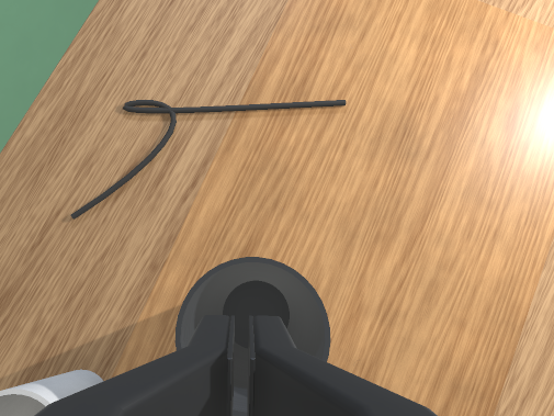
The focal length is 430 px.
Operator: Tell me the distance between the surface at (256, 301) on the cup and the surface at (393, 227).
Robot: approximately 128mm
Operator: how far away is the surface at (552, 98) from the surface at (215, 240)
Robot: approximately 314mm
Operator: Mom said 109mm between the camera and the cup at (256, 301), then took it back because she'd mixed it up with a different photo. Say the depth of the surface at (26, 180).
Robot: approximately 360mm
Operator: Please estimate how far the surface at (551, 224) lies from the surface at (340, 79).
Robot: approximately 211mm
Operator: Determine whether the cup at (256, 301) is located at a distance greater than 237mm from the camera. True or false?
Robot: true
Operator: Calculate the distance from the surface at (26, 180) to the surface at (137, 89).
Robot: approximately 124mm
